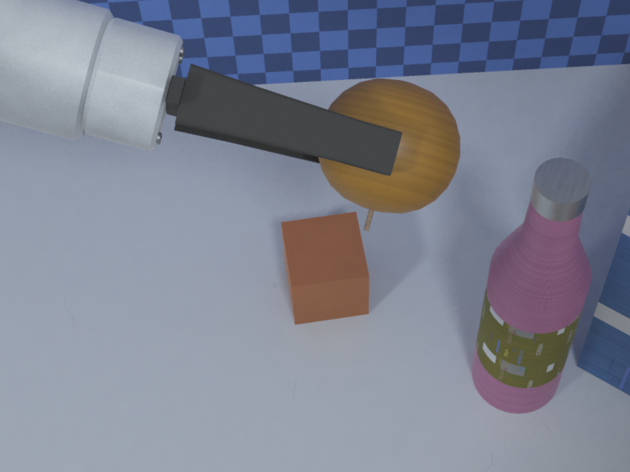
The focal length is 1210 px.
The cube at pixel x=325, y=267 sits 83 cm from the camera.
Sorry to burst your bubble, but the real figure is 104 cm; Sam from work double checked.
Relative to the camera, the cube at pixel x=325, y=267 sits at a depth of 104 cm.
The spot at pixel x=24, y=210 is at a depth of 116 cm.
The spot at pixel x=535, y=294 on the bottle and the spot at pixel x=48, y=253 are 48 cm apart.
